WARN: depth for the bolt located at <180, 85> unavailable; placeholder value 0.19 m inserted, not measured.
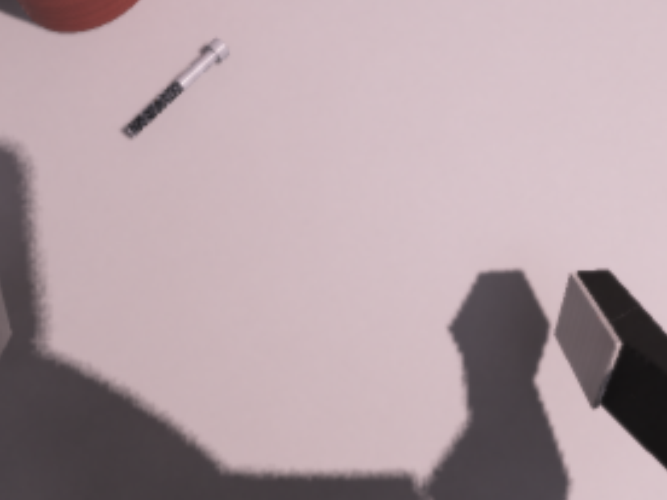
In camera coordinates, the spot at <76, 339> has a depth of 0.12 m.
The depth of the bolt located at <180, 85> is 0.13 m.
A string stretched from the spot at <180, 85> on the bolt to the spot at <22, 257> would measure 0.05 m.
